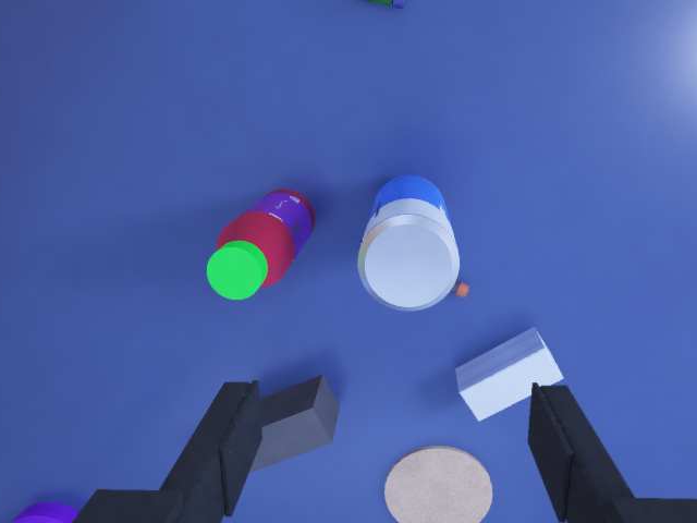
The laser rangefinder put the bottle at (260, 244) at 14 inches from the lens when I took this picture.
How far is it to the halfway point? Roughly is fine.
7 inches.
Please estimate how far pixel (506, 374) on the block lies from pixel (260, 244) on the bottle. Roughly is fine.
9 inches.
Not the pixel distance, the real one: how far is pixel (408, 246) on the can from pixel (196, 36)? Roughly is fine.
10 inches.
